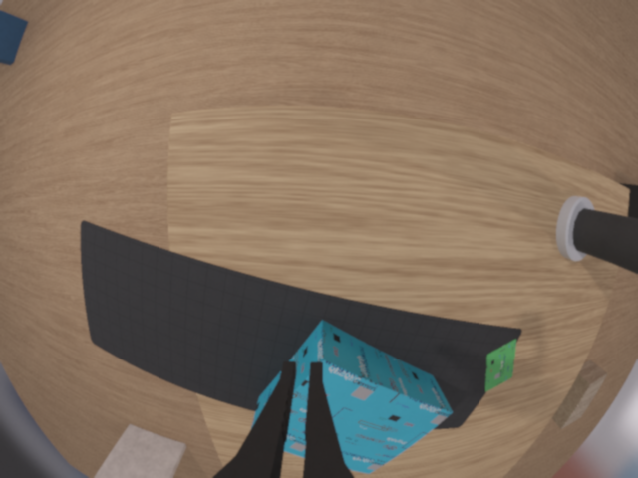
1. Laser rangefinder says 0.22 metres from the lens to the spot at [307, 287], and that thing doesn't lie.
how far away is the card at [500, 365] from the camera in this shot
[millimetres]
243 mm
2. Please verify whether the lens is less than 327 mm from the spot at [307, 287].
yes
